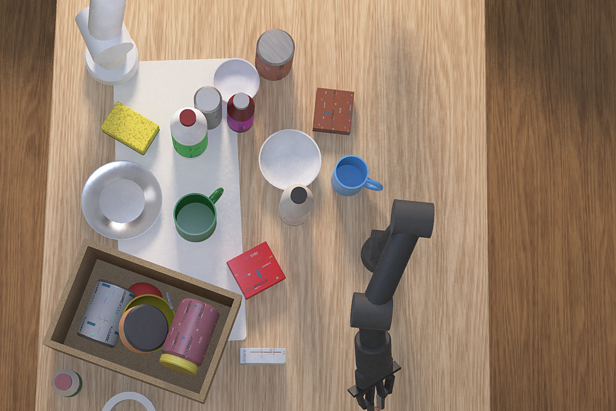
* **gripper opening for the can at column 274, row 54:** 0.07 m
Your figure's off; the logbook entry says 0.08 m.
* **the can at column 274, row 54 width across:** 0.08 m
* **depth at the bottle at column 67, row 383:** 2.49 m
